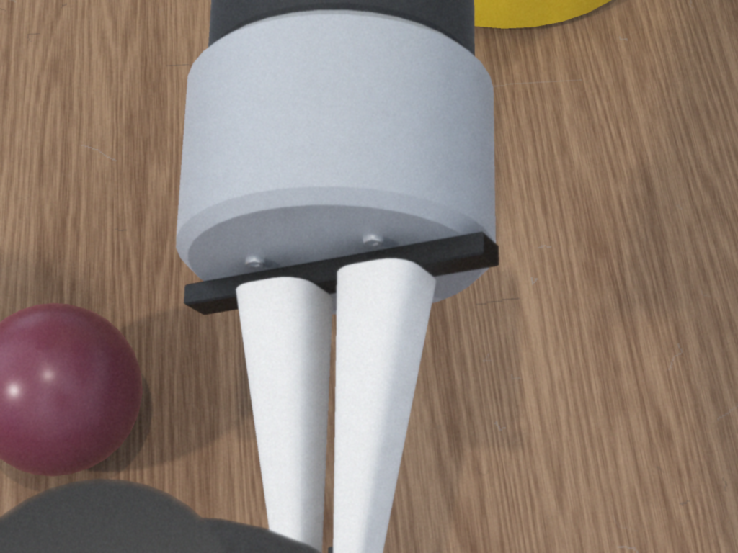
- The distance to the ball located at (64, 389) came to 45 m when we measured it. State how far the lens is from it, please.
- It looks closer to 45.4 centimeters, so I'd double-check that 45 m.
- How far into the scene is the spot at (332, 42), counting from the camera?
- The spot at (332, 42) sits about 35.4 centimeters away.
